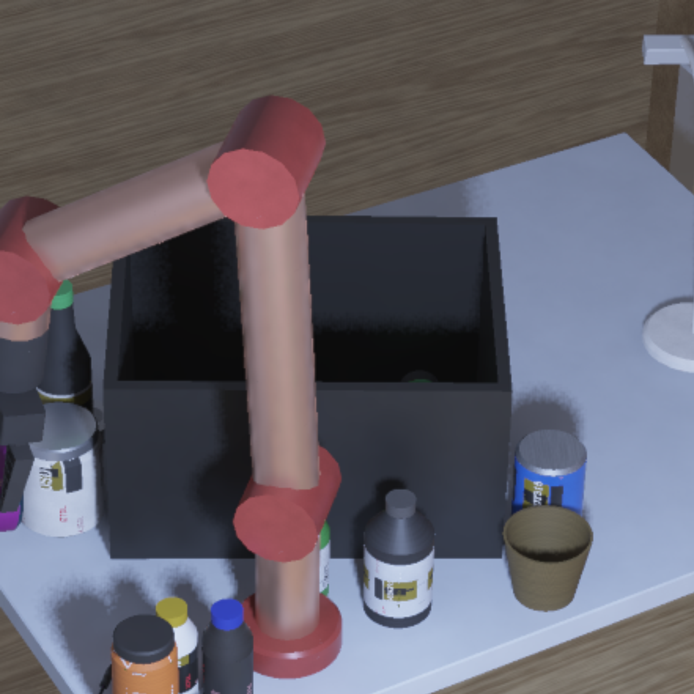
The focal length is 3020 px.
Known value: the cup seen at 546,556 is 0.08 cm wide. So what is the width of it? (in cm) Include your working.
0.08 cm can't be right, so I'll go by the picture.
Depth ≈ 302.1 cm
Endpoints: (507, 558), (586, 558)
Size in pixels = 586 − 507 = 79 px
Real size = depth × size in pixels ÷ focal length = 302.1 × 79 ÷ 3020 = 7.9 cm
